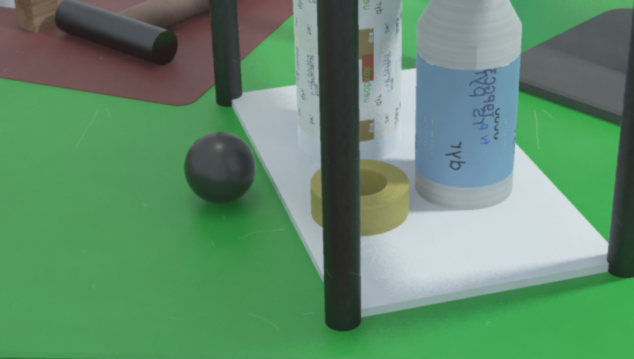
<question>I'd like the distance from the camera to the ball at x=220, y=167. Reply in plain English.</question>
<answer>The range from the camera to the ball at x=220, y=167 is 72.1 centimetres.</answer>
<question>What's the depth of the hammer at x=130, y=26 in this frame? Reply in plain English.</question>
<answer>The distance between the lens and the hammer at x=130, y=26 is 93 centimetres.</answer>
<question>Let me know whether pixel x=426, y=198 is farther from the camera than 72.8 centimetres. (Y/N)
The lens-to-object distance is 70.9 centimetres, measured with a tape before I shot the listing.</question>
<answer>N</answer>
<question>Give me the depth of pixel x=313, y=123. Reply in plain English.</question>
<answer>The z-distance from the camera to pixel x=313, y=123 is 74.7 centimetres.</answer>
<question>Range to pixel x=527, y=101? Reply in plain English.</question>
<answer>The scene depth at pixel x=527, y=101 is 83.2 centimetres.</answer>
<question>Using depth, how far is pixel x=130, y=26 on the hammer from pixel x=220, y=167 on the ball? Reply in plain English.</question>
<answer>The direct distance between pixel x=130, y=26 on the hammer and pixel x=220, y=167 on the ball works out to 24.1 centimetres.</answer>
